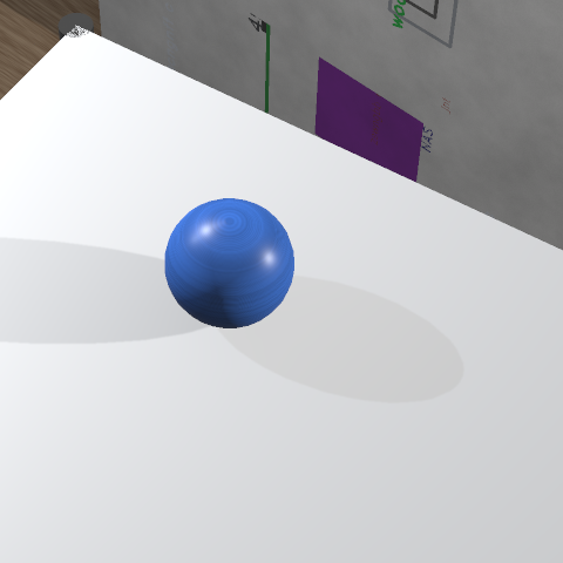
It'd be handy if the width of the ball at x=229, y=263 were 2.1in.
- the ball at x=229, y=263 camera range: 20.4in.
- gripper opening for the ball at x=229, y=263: 1.5in.
